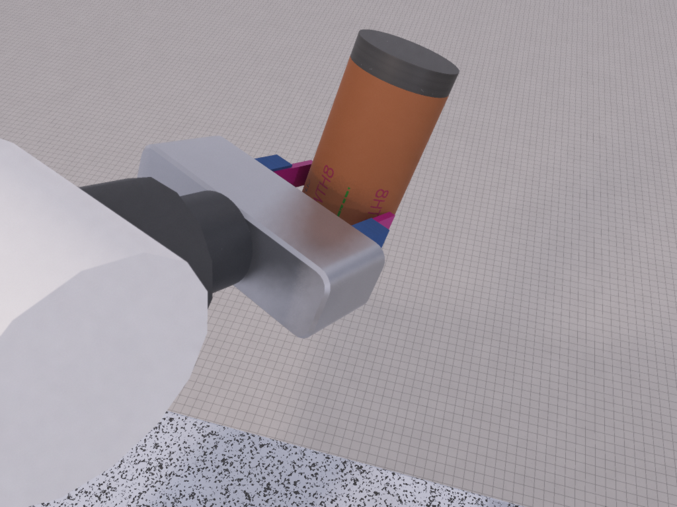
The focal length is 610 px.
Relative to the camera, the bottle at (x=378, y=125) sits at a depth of 36.6 centimetres.
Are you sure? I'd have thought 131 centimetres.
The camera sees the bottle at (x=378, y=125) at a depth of 36.6 centimetres.
